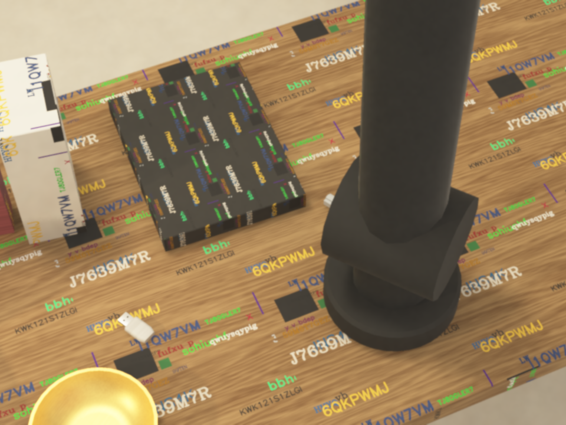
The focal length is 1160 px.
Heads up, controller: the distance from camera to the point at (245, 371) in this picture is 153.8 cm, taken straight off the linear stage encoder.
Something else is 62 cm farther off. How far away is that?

215.8 cm

